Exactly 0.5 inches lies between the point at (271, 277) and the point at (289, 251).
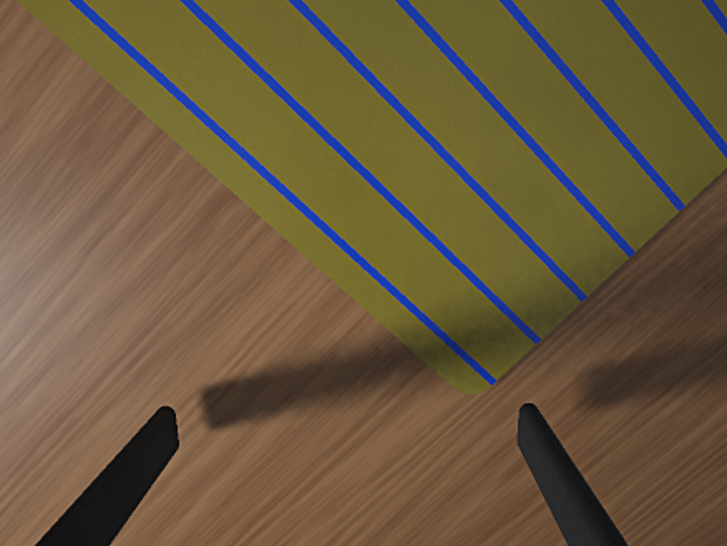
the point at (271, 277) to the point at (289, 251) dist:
0.5 inches
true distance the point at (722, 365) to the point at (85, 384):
10.4 inches
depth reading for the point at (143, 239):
7 inches
